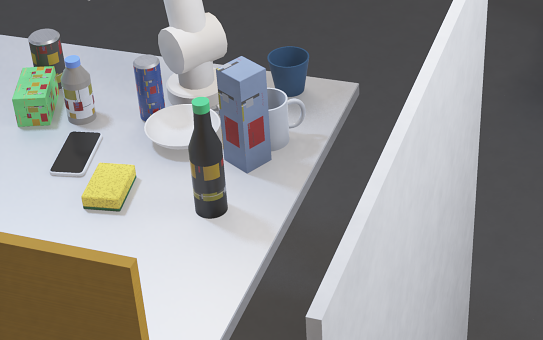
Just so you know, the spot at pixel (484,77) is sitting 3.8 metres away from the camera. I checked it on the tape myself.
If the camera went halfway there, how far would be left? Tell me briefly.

Going by the figure you gave, it's 1.9 metres.

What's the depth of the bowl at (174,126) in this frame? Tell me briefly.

It's 2.37 metres away.

